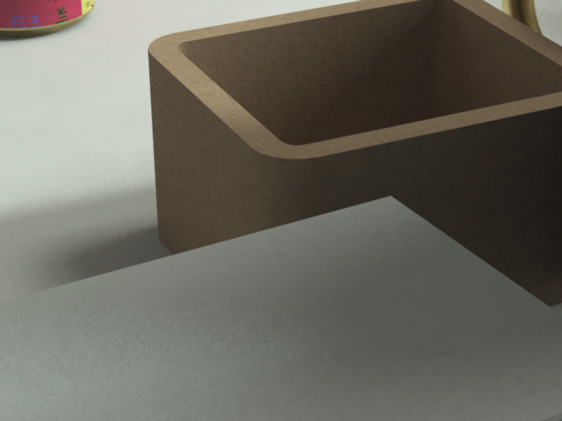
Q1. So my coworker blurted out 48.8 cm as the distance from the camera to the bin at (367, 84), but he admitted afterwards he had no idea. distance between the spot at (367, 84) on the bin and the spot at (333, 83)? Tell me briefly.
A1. Straight line: 1.1 cm.

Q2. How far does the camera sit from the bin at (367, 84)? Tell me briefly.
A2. Approximately 50.7 cm.

